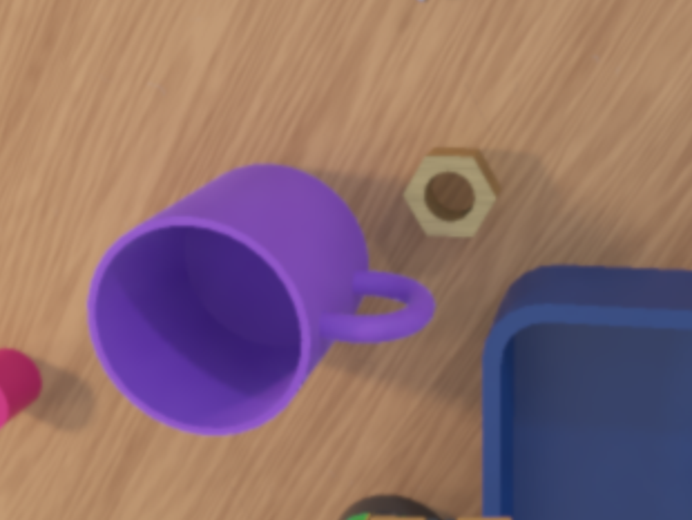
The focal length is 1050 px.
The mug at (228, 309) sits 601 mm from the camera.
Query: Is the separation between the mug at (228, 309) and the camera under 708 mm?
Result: yep
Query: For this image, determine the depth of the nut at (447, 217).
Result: The camera sees the nut at (447, 217) at a depth of 539 mm.
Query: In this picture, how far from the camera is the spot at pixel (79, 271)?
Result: The spot at pixel (79, 271) is at a depth of 625 mm.
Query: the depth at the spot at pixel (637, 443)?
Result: Relative to the camera, the spot at pixel (637, 443) sits at a depth of 561 mm.
